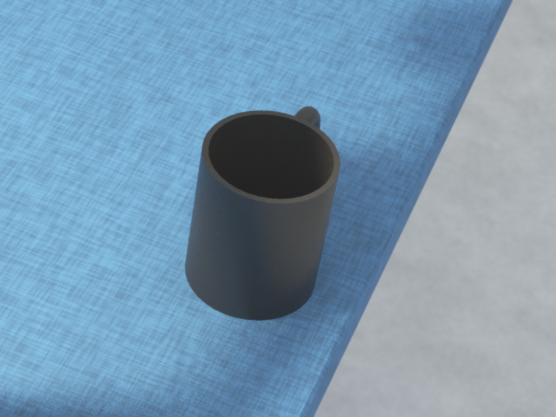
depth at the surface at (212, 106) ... 100.6 centimetres
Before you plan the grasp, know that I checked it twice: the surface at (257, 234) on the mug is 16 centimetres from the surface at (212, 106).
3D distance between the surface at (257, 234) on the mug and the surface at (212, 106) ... 16 centimetres
